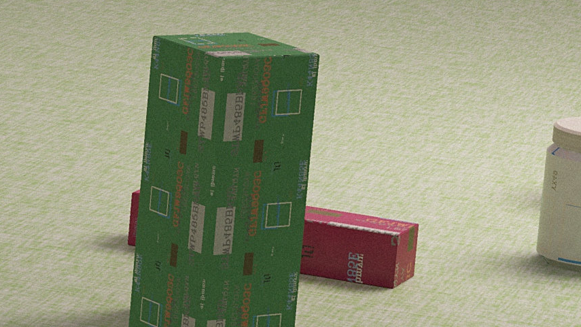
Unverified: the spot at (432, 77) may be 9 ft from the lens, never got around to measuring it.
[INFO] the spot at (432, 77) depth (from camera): 11 ft
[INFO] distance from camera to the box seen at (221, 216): 7 ft
